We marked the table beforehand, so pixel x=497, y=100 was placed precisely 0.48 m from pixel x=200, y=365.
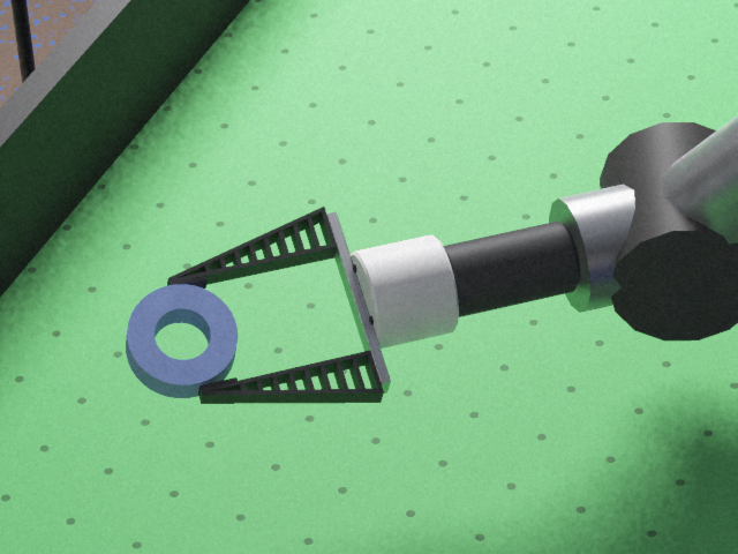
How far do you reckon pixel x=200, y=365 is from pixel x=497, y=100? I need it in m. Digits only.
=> 0.48
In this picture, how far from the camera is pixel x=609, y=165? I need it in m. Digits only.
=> 1.93
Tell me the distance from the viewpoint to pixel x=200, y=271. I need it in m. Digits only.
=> 1.86
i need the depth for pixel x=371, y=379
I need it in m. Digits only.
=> 1.85
